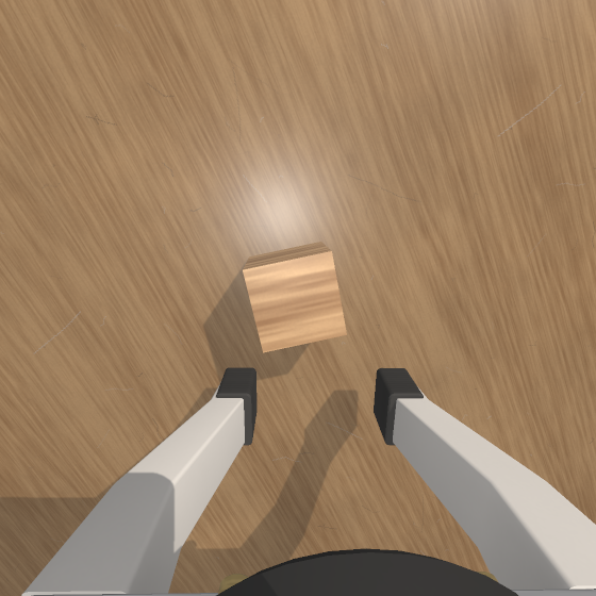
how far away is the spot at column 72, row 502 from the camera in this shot 6.4 inches
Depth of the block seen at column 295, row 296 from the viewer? 4.5 inches
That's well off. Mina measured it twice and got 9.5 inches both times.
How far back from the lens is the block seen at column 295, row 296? 9.5 inches
